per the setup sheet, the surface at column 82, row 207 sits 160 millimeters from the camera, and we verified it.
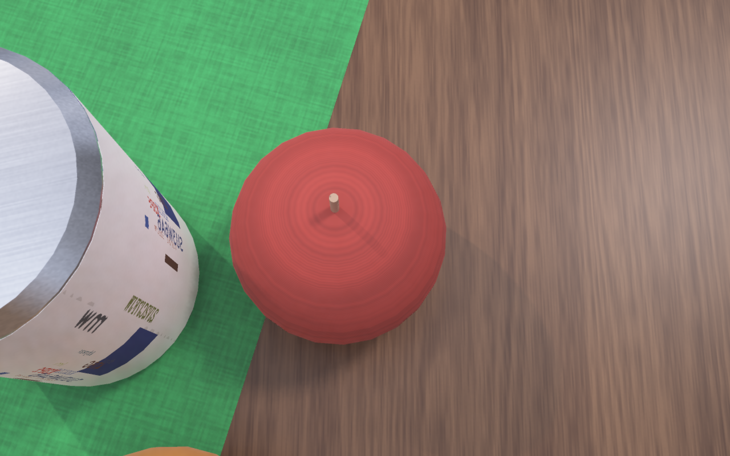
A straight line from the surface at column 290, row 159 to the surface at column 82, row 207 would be 71 millimeters long.
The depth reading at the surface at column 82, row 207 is 160 millimeters.
